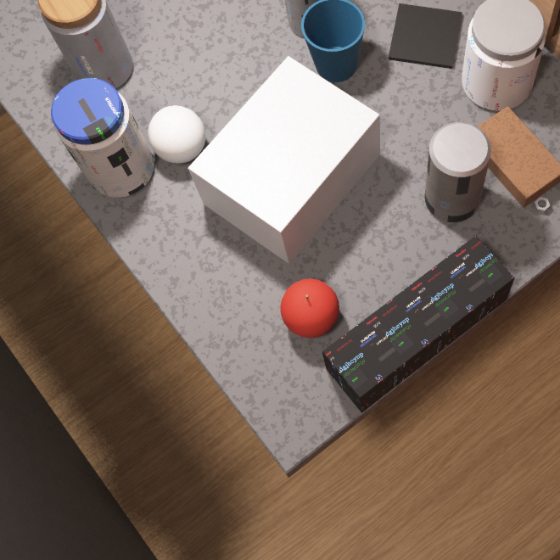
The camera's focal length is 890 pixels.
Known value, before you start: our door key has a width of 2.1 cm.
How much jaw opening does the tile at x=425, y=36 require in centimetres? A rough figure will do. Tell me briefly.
The span of the tile at x=425, y=36 from edge to edge is 8 cm.
